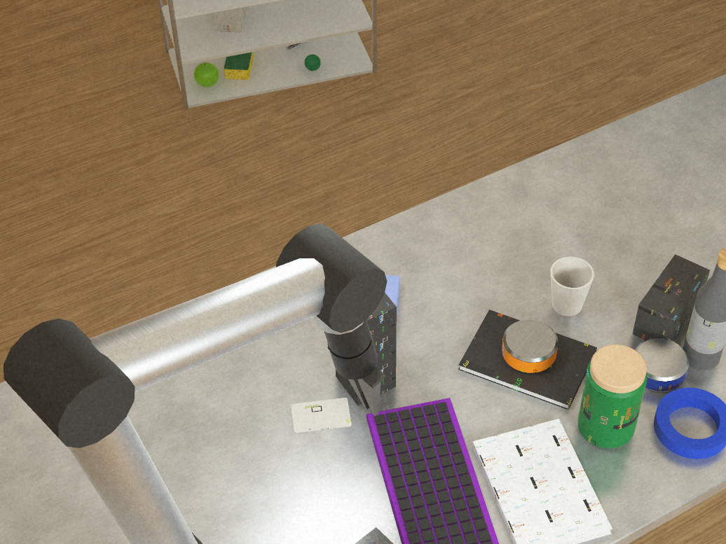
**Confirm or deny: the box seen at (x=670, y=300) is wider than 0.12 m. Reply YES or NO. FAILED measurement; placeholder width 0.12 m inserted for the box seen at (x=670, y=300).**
NO

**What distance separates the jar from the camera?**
1.9 m

